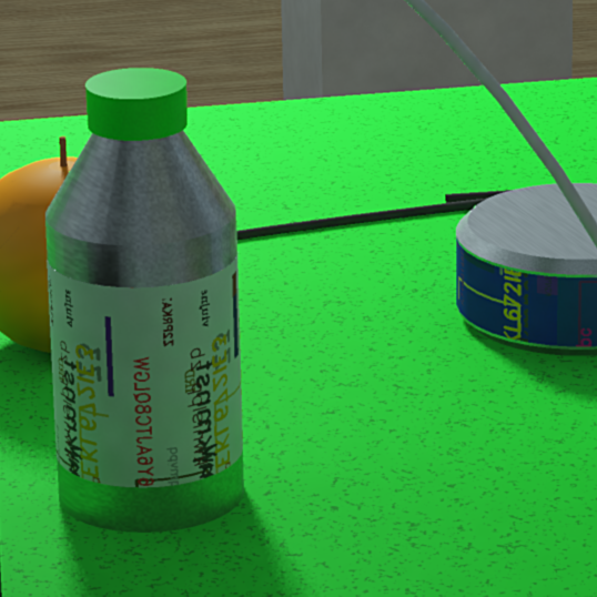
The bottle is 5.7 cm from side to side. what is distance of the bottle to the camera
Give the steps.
Actual size = 5.7 cm, as given
Endpoints: (49, 303), (238, 296)
Apparent size = √((238 − 49)² + (303 − 296)²) = 189 px
Focal length ≈ 3580 px
Distance = focal length × actual size / apparent size = 3580 × 5.7 / 189 = 108.0 cm
